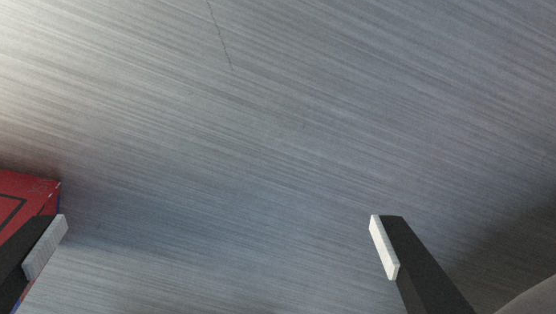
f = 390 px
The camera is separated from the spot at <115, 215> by 14 cm.
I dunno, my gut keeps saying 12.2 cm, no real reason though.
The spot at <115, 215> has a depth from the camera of 14 cm.
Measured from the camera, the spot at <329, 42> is 11.6 cm away.
